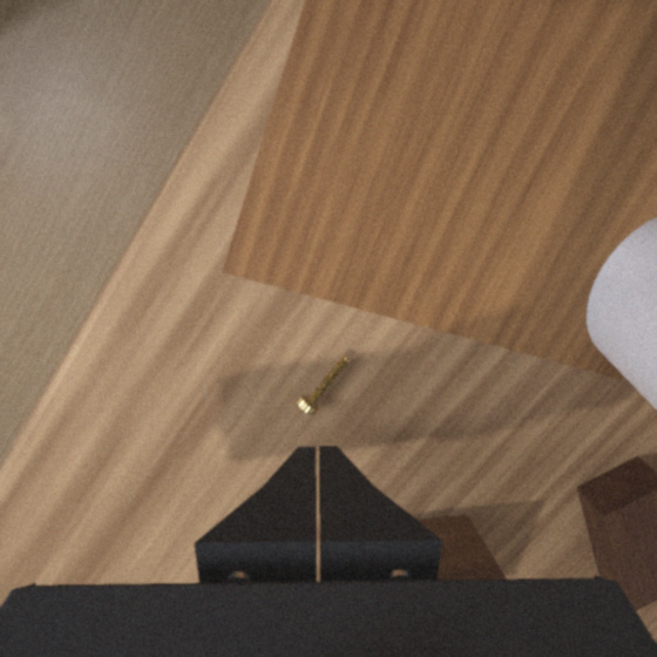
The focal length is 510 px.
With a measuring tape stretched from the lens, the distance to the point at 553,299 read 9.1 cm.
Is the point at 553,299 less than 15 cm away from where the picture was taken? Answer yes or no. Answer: Yes.
